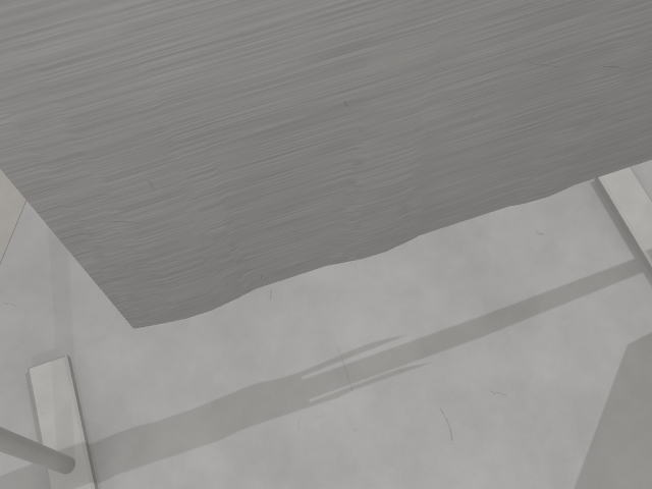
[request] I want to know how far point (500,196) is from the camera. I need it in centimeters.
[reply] Estimated at 31 cm.
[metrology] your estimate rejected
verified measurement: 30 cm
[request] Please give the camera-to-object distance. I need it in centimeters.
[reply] 30 cm.
